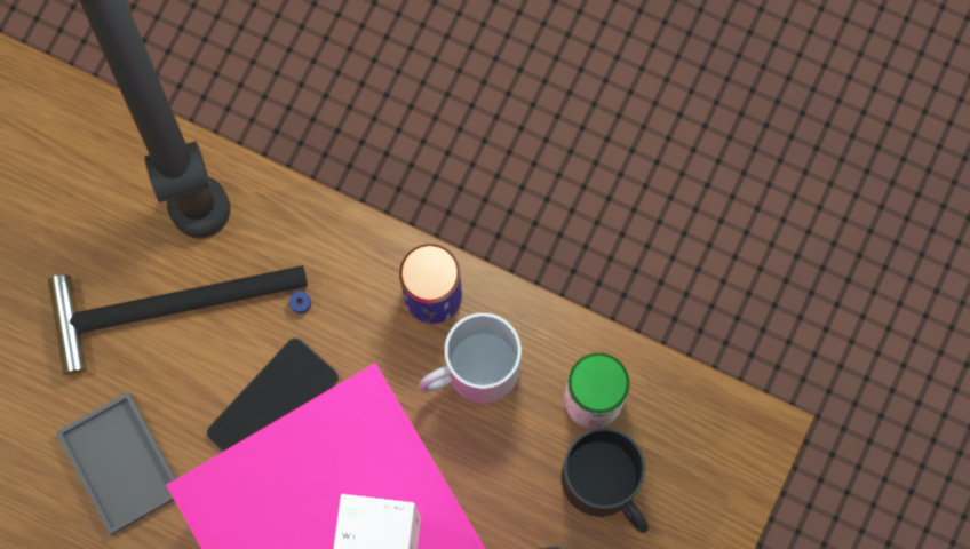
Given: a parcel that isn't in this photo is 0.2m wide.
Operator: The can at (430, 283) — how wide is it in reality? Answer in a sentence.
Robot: The true width of the can at (430, 283) is 0.06m.
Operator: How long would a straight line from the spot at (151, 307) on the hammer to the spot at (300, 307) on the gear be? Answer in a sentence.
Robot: As the crow flies, the spot at (151, 307) on the hammer to the spot at (300, 307) on the gear is 0.17m.
